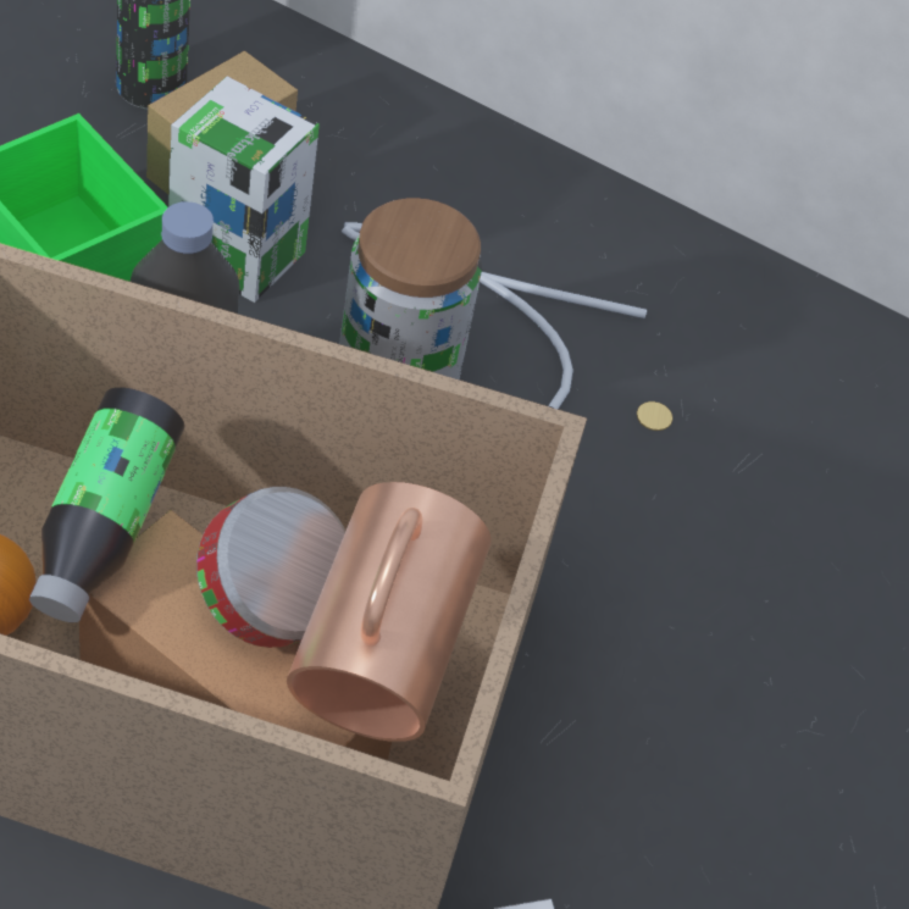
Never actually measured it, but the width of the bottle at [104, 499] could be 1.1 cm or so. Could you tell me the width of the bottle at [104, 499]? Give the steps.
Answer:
Depth: about 110.2 cm
Edge pixels: (61, 487), (142, 524)
Size in pixels = sqrt((142 - 61)^2 + (524 - 487)^2) = 89 px
Focal length: about 1980 px
True size = depth * size in pixels / focal length = 110.2 * 89 / 1980 = 5.0 cm
